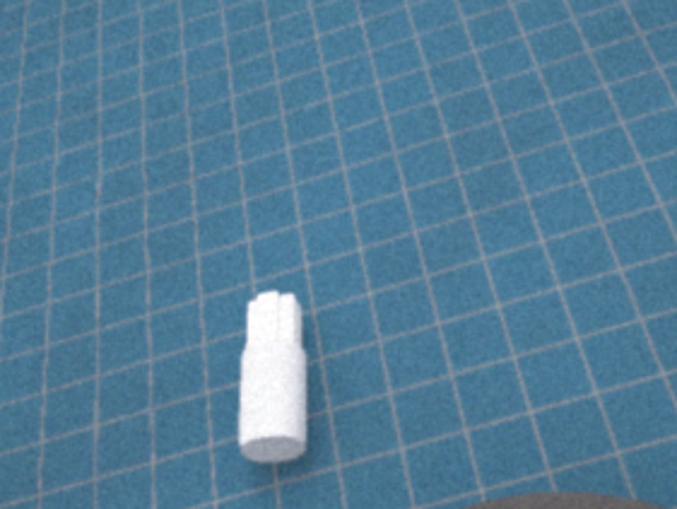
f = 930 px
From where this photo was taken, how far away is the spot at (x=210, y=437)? It's 9 inches away.
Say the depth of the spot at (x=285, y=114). 11.5 inches.
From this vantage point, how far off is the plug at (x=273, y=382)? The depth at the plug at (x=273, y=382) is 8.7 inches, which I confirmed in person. It's 8.7 inches away.
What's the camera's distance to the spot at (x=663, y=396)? 8 inches from the camera.
